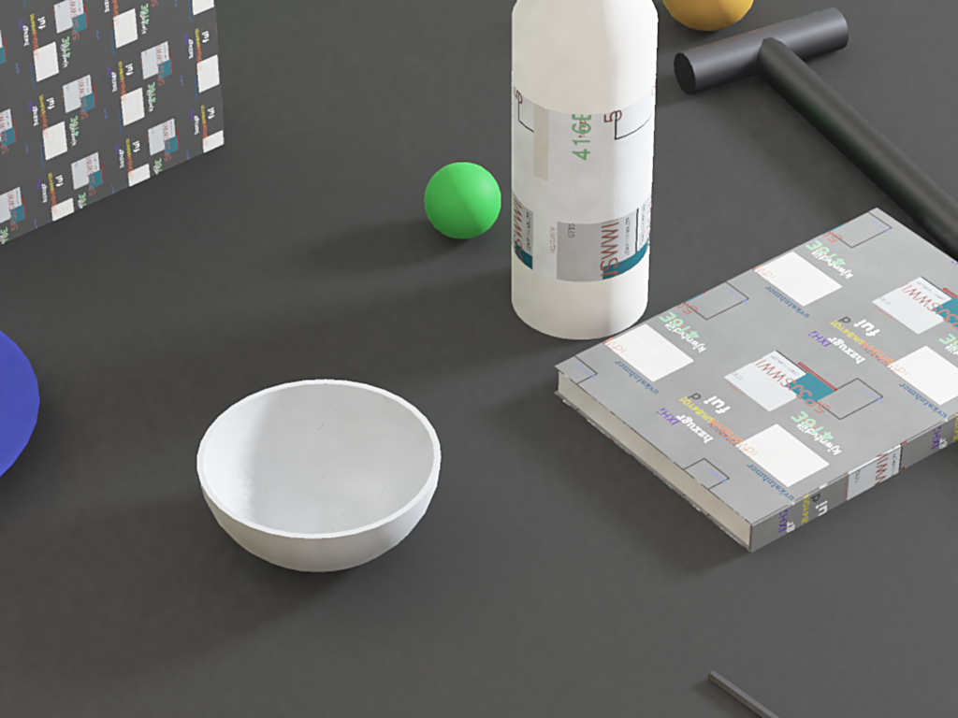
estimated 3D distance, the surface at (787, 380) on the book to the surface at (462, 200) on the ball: 23 cm
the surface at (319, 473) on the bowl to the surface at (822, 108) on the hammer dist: 43 cm
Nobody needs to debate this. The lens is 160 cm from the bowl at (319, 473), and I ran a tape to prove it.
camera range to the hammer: 183 cm
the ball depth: 174 cm
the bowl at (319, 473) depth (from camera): 160 cm
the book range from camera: 164 cm
